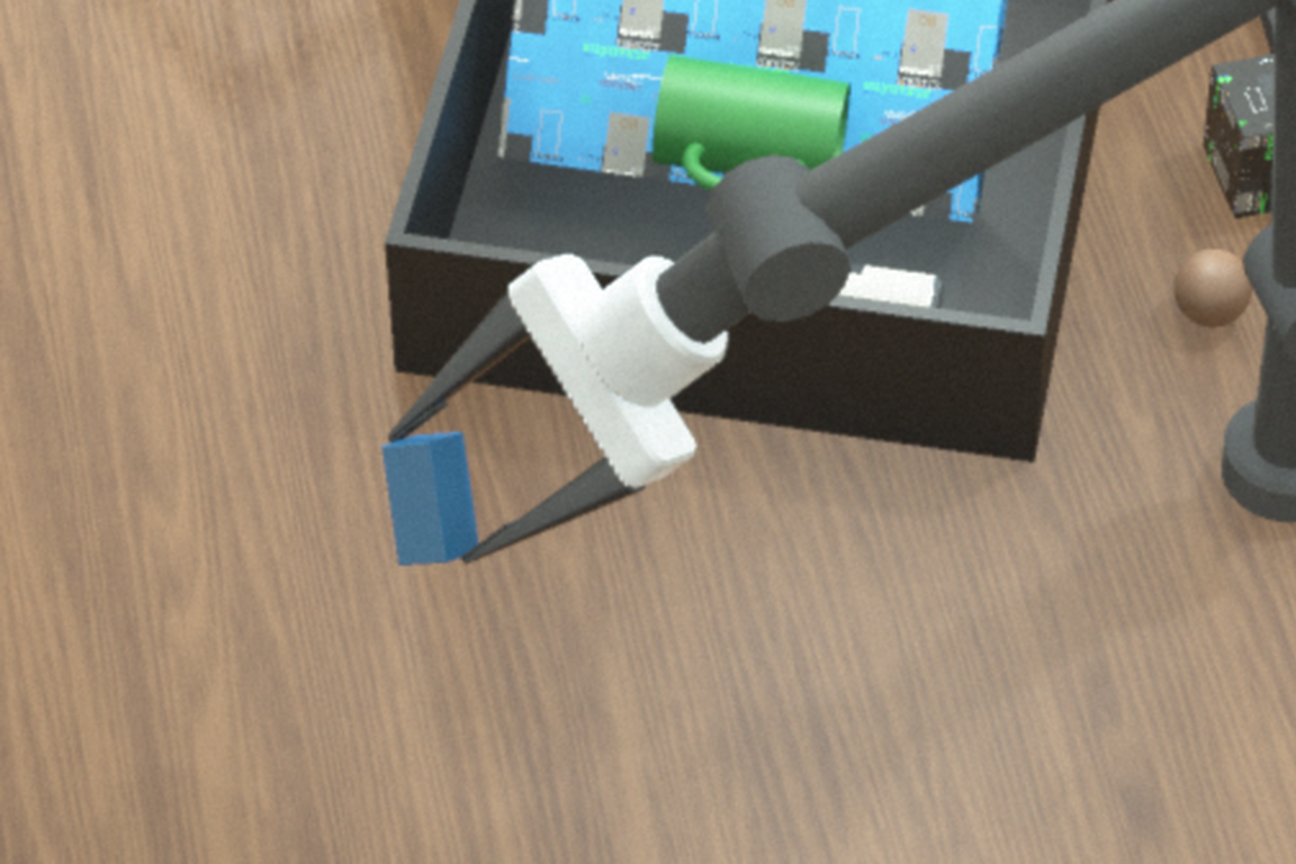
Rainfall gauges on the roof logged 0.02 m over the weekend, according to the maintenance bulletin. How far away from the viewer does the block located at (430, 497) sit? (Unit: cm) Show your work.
Real span ≈ 4.3 cm
Edge pixels: (392, 504), (468, 493)
Apparent span = √((468 - 392)² + (504 - 493)²) = 77 px
Focal length ≈ 4850 px
Depth = focal length × real span / apparent span = 4850 × 4.3 / 77 = 270.8 cm
